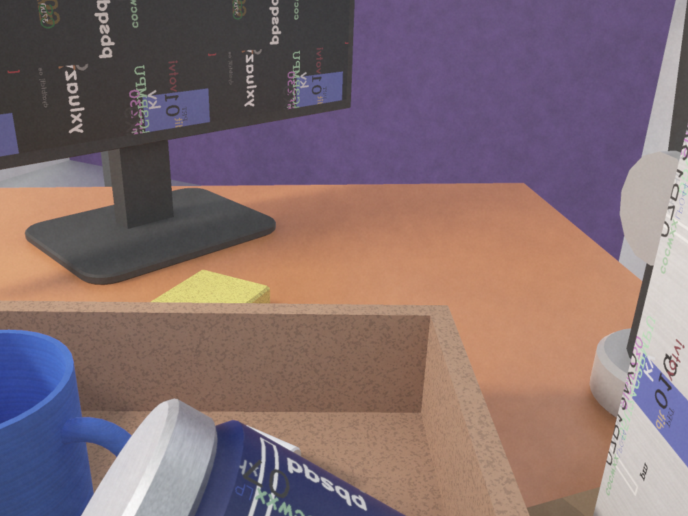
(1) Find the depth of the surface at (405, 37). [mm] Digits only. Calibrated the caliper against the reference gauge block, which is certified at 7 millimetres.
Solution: 2680
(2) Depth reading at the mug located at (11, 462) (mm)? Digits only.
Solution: 252
